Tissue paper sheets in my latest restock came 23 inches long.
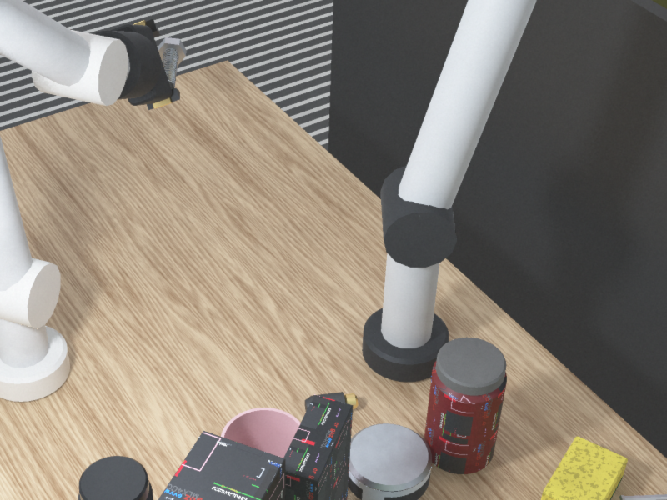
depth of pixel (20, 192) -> 59.6 inches
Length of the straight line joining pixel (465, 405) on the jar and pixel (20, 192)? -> 27.2 inches
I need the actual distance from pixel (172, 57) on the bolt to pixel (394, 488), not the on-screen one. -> 24.5 inches
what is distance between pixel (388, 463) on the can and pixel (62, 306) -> 17.3 inches
